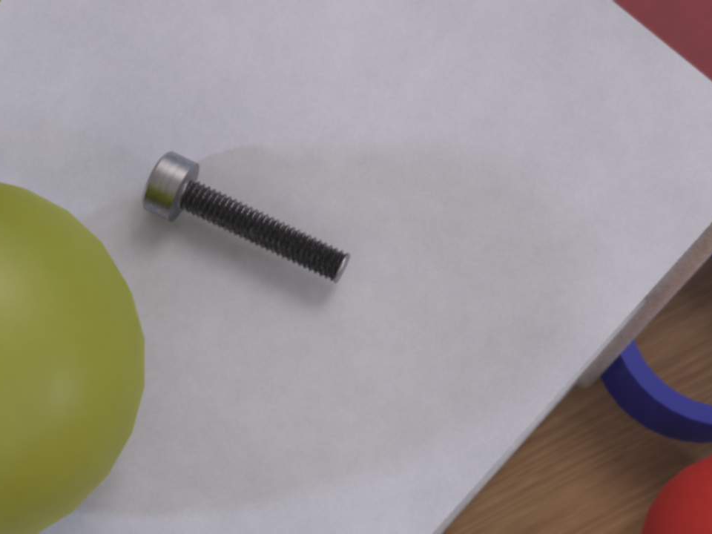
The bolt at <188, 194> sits 35 centimeters from the camera.
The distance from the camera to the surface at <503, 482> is 65 centimeters.
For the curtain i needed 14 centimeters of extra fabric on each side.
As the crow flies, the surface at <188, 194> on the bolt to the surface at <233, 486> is 7 centimeters.
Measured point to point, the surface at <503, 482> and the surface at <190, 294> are 32 centimeters apart.
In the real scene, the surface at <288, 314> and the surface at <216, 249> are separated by 2 centimeters, point to point.
